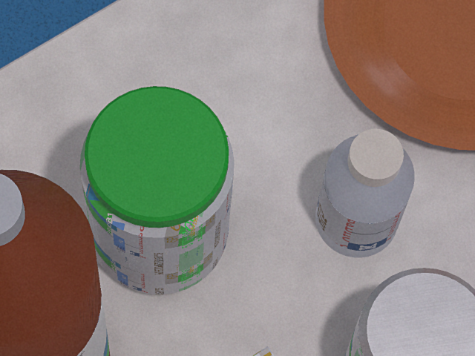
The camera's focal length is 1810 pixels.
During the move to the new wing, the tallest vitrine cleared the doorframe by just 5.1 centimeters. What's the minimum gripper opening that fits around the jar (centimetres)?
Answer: about 8.2 centimetres
